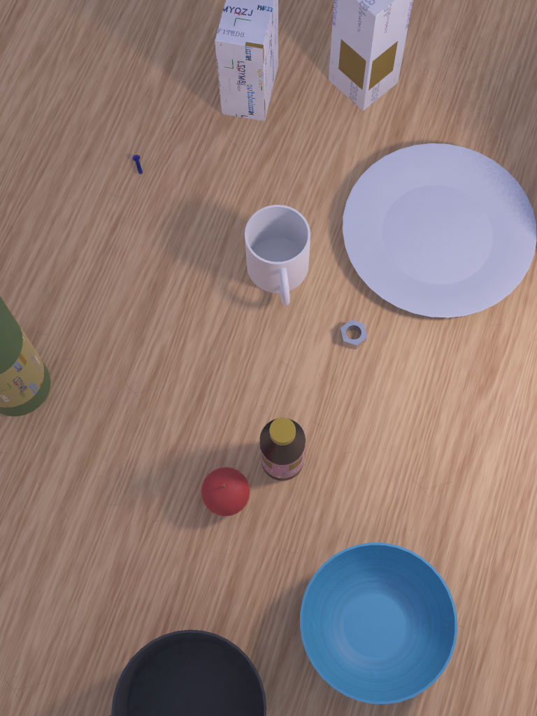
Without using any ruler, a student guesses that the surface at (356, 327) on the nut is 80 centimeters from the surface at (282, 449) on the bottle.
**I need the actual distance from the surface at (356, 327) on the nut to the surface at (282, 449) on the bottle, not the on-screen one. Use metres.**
0.24

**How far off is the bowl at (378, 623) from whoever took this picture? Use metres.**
1.25

